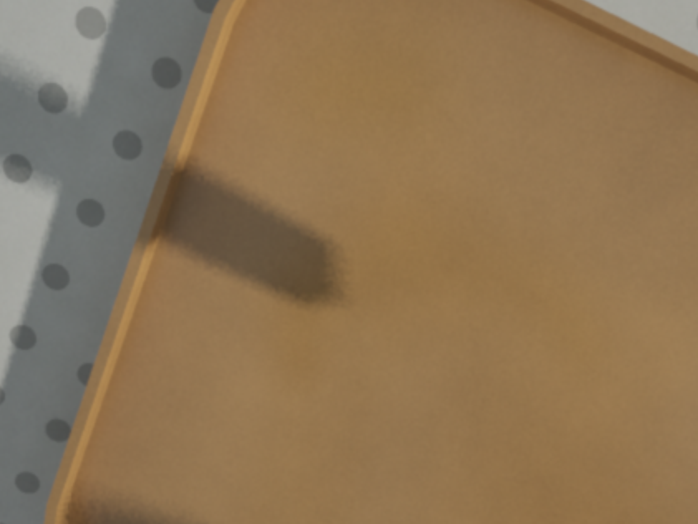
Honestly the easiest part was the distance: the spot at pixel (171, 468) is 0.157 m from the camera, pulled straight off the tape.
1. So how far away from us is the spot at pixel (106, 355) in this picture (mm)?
approximately 141 millimeters
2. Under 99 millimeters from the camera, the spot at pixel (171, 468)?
no
